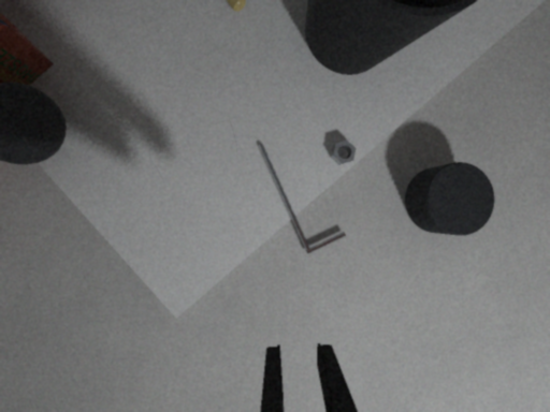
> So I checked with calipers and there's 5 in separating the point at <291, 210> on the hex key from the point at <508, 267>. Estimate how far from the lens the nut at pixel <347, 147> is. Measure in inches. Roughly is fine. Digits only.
7
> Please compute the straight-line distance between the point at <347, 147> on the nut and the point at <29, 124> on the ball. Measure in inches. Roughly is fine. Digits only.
5
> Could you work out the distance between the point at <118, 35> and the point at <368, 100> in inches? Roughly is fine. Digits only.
5
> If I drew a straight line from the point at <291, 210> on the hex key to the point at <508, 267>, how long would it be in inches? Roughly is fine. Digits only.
5
